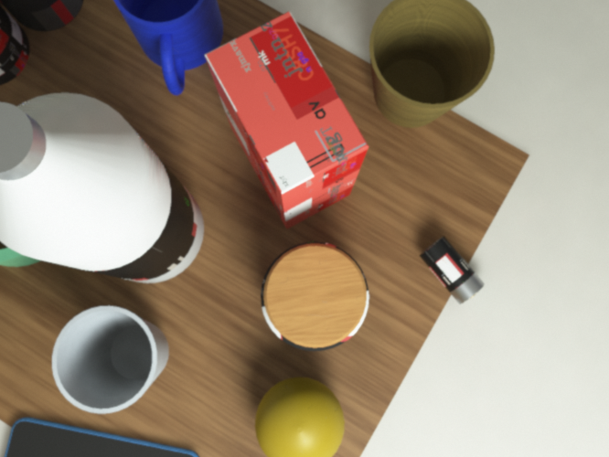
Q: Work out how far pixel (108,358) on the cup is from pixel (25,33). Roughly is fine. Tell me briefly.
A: Looks like 28 cm.
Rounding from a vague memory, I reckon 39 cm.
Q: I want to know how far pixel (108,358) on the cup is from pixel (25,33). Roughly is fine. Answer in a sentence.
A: I get 28 cm.
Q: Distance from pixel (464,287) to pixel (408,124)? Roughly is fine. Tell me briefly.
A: Roughly 14 cm.
